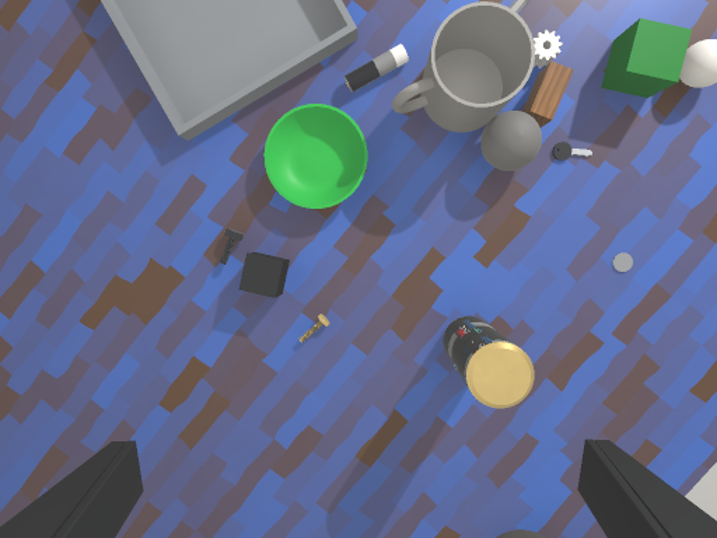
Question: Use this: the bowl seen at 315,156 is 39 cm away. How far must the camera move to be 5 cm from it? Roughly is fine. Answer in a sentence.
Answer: That comes to 34 cm.

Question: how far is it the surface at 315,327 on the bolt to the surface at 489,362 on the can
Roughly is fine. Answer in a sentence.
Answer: Measured in 3D, the distance from the surface at 315,327 on the bolt to the surface at 489,362 on the can is 16 cm.

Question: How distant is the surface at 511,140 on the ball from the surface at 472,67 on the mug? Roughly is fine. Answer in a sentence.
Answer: In the real scene, the surface at 472,67 on the mug and the surface at 511,140 on the ball are separated by 8 cm, point to point.

